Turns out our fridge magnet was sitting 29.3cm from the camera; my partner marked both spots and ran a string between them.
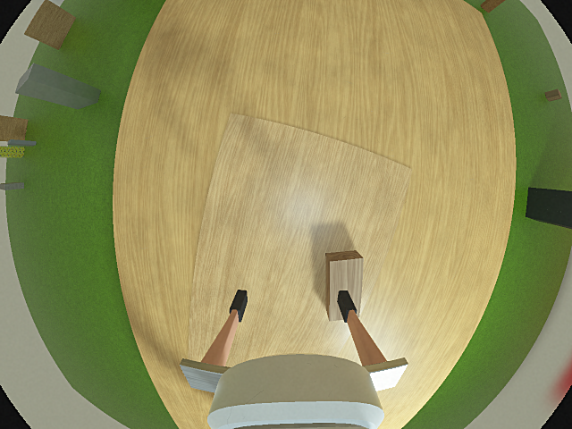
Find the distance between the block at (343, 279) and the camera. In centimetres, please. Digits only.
24.1
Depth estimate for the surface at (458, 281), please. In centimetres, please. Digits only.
27.5
